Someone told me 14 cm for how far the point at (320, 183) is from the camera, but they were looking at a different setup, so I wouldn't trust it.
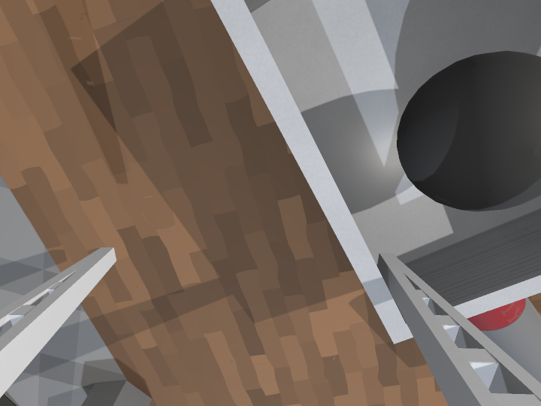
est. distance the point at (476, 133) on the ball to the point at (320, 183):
3.8 cm.
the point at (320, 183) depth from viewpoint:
8.4 cm.
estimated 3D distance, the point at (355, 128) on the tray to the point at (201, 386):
15.4 cm.
